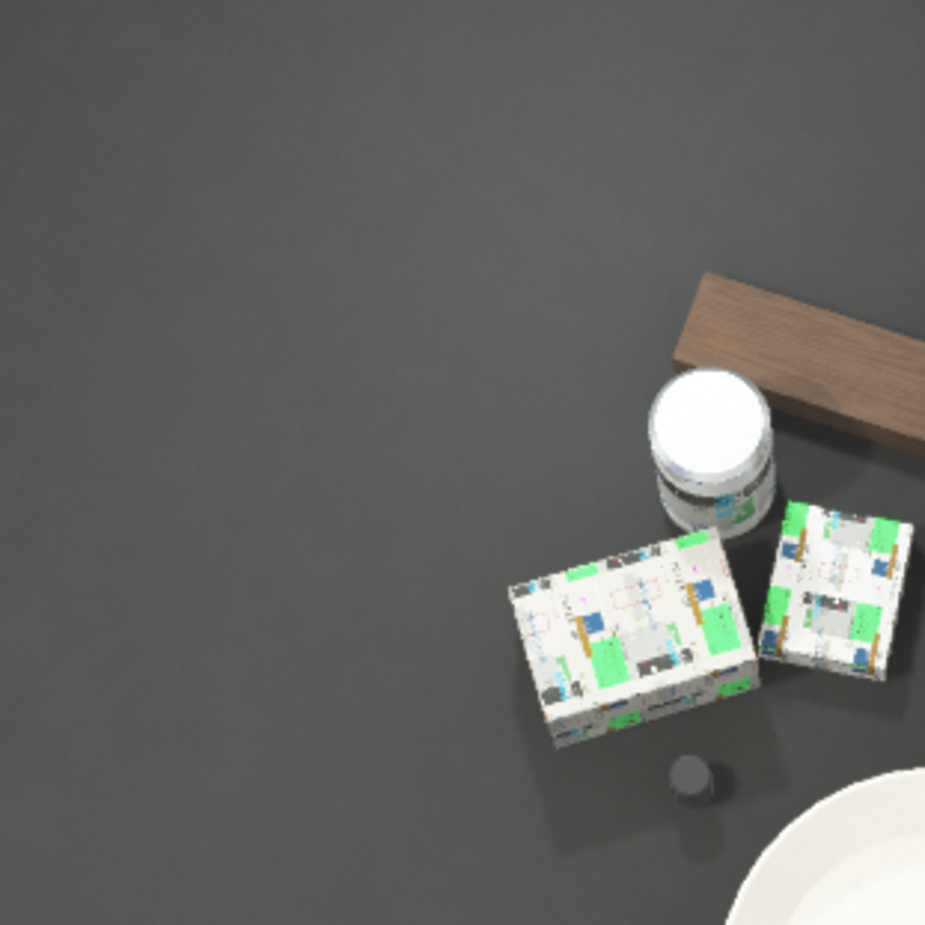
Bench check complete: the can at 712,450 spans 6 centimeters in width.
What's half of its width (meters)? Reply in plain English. That would be 0.03 metres.
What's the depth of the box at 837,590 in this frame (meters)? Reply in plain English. 2.16 metres.
